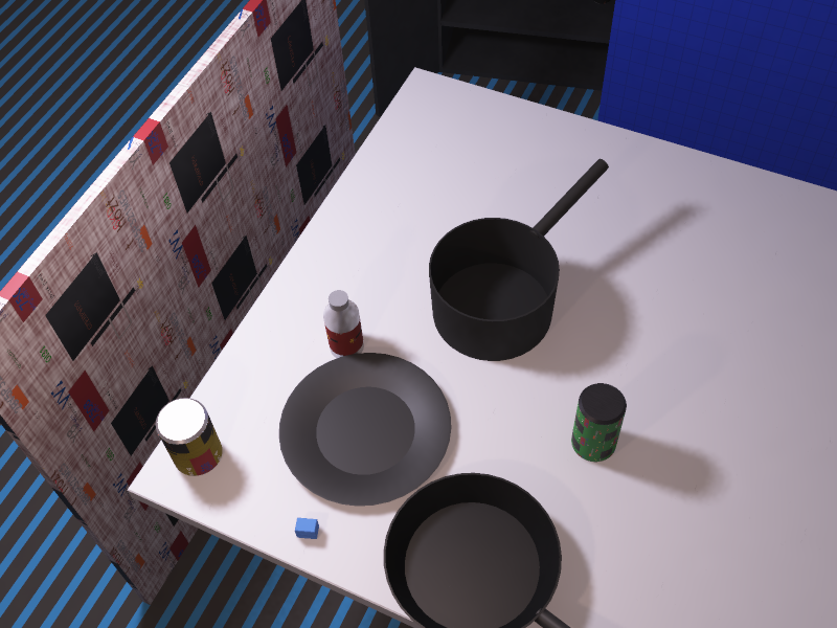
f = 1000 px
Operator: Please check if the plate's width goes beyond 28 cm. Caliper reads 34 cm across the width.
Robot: Yep.
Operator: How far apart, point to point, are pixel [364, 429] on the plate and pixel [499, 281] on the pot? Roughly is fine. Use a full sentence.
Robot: The segment joining pixel [364, 429] on the plate and pixel [499, 281] on the pot has a length of 46 cm.
